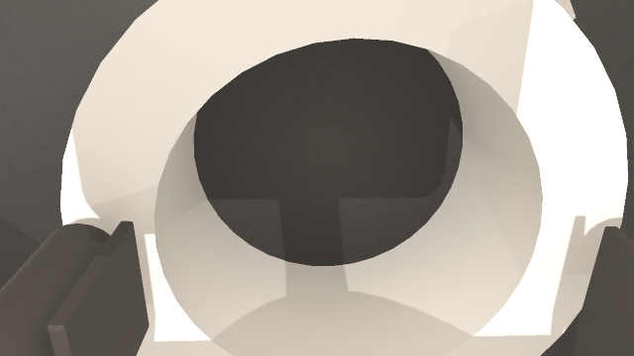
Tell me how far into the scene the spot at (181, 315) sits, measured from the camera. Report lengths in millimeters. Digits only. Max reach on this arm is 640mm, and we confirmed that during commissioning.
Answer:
106
